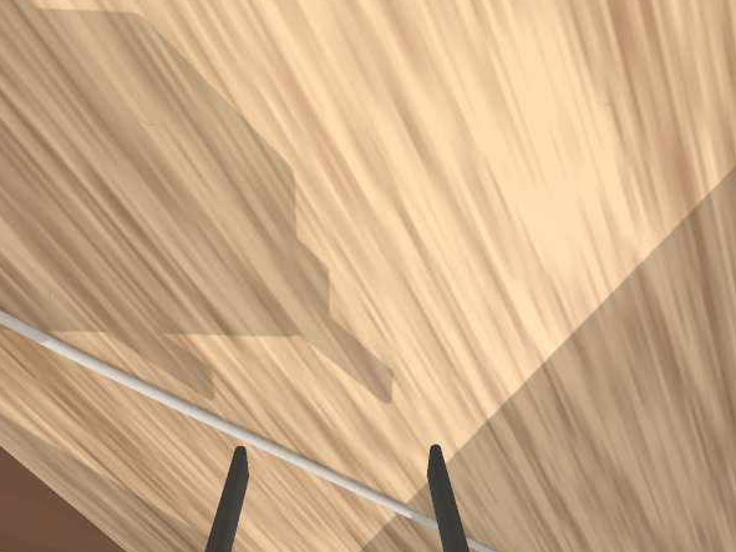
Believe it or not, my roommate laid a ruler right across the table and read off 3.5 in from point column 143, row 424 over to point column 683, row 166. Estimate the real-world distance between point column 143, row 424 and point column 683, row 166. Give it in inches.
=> 3.5
